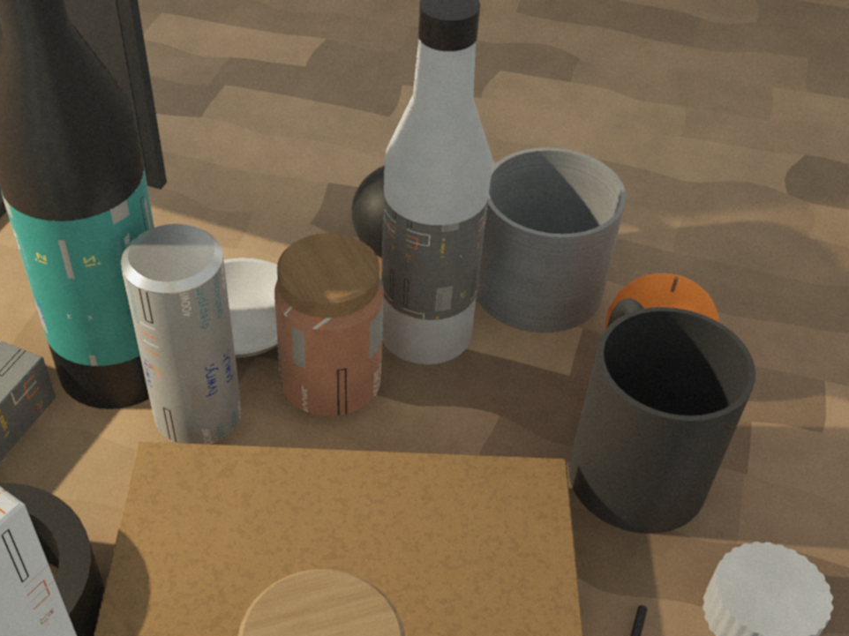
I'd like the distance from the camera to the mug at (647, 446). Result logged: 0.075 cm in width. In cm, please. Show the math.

0.075 cm can't be right, so I'll go by the picture.
True span ~ 7.5 cm
Edge pixels: (587, 392), (726, 448)
Span in pixels = sqrt((726 - 587)**2 + (448 - 392)**2) = 150 px
Focal length ~ 1090 px
Depth = focal length * true span / span in pixels = 1090 * 7.5 / 150 = 54.5 cm
